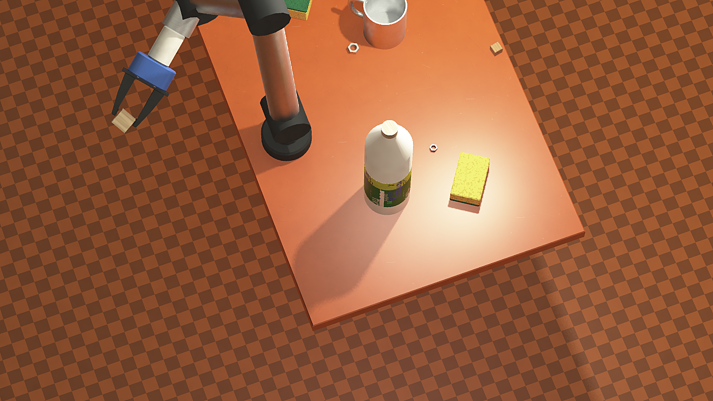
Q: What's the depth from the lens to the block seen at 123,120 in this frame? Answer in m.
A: 4.39 metres
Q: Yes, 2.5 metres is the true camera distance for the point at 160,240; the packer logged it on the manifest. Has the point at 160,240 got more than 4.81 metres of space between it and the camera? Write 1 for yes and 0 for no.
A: 0
